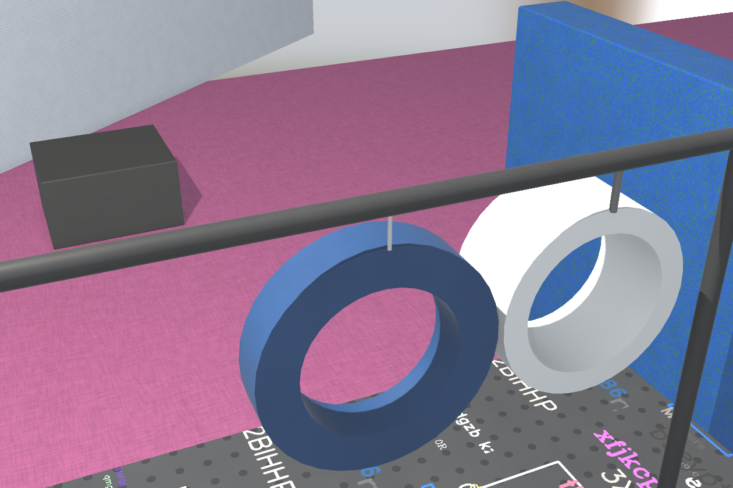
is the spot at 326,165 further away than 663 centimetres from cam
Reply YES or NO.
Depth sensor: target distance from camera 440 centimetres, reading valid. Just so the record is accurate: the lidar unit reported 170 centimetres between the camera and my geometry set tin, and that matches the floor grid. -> NO.
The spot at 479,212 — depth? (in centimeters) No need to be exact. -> 393 centimetres.
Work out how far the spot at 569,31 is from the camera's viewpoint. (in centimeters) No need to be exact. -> 250 centimetres.
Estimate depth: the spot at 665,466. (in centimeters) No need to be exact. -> 62 centimetres.
